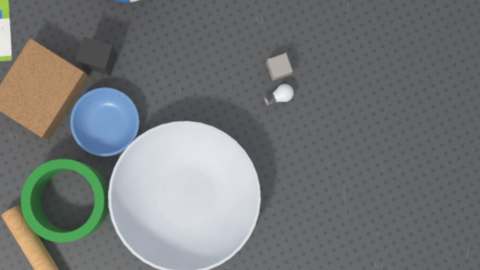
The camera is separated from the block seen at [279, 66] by 31.2 inches.
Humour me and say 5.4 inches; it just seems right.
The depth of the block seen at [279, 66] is 31.2 inches.
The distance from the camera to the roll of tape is 30.8 inches.
